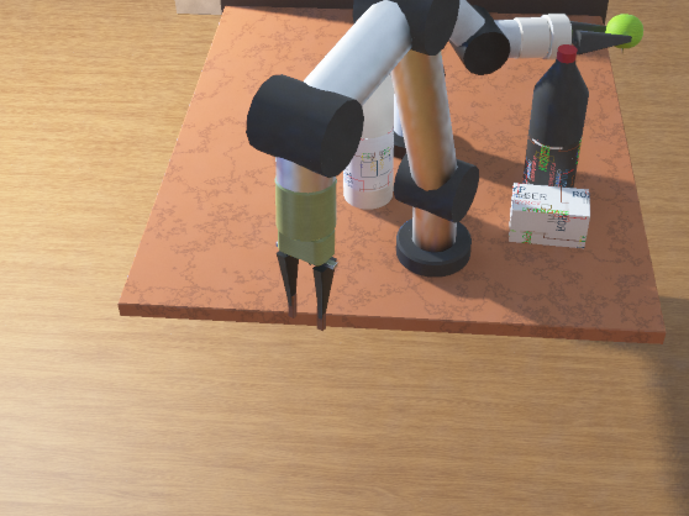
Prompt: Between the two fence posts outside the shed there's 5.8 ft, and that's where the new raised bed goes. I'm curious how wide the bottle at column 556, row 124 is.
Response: 0.3 ft

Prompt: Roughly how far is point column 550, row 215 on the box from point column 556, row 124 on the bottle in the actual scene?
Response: 0.5 ft

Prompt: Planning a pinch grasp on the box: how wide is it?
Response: 0.4 ft

